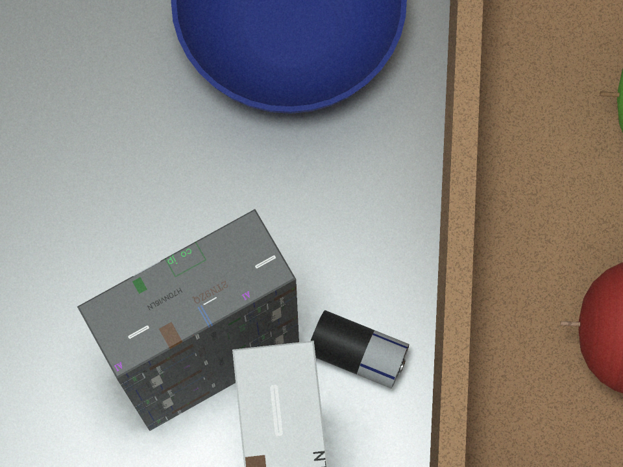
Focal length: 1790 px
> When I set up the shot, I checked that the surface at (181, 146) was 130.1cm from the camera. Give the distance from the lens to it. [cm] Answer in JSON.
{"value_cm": 130.1}
